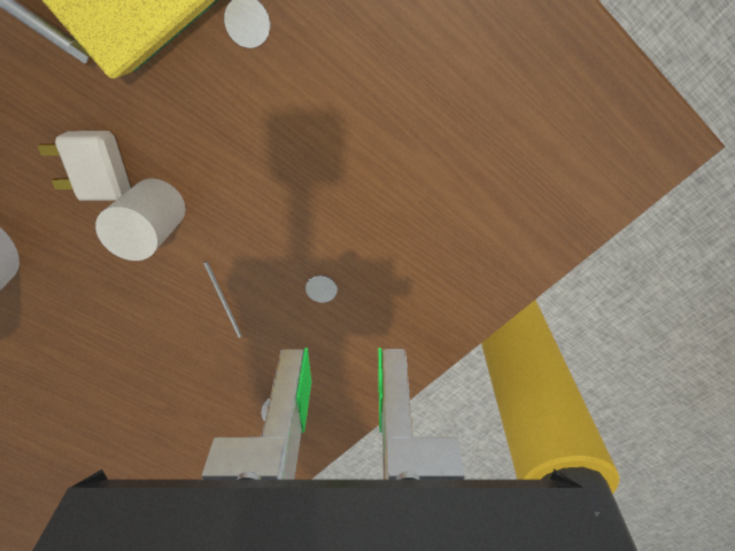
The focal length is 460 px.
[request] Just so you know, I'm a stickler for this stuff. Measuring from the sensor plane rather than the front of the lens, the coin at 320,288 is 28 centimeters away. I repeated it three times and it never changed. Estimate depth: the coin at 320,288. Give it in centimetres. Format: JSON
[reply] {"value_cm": 28}
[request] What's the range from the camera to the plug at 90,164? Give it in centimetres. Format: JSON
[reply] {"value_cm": 22.9}
